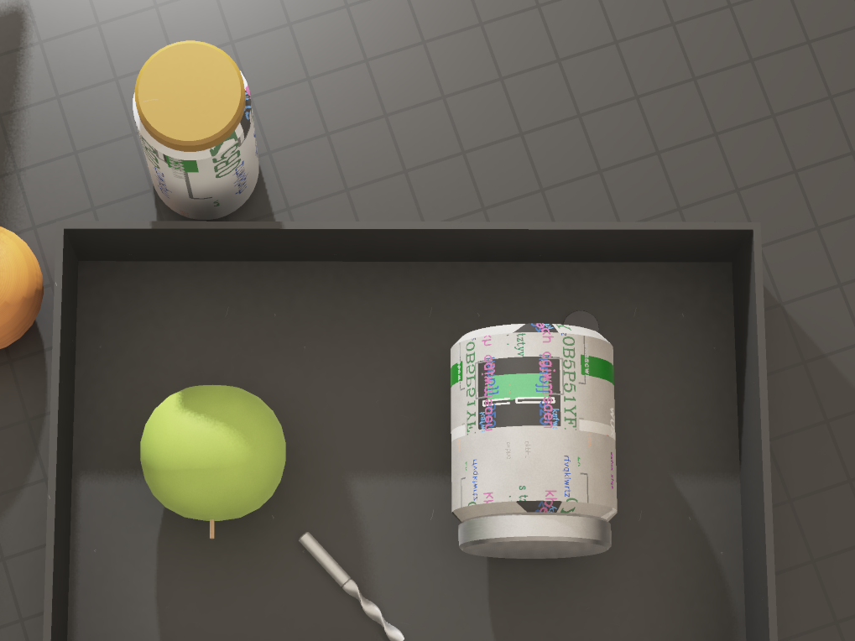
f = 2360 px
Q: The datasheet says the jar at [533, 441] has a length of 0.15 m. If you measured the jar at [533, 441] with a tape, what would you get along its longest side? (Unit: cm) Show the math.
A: Physical size = 15.0 cm (from the question)
There's nothing to calculate: the length is 15.0 cm.
